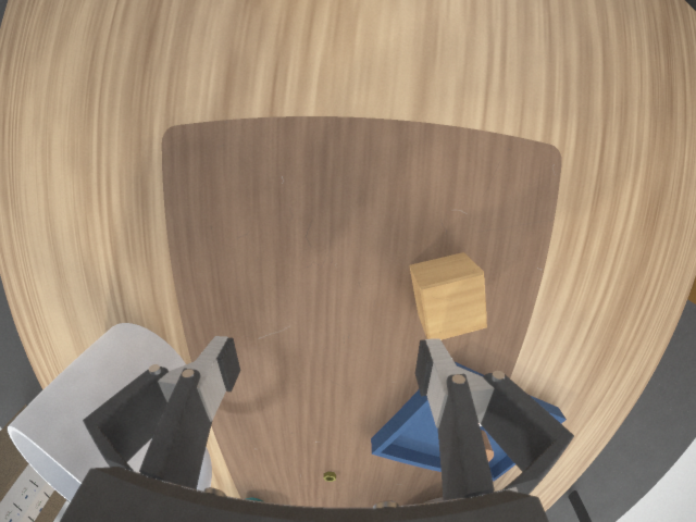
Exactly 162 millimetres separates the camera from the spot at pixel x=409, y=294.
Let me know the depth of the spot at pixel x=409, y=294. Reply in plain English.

In camera coordinates, the spot at pixel x=409, y=294 has a depth of 162 millimetres.

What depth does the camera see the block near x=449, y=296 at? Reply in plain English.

In camera coordinates, the block near x=449, y=296 has a depth of 130 millimetres.

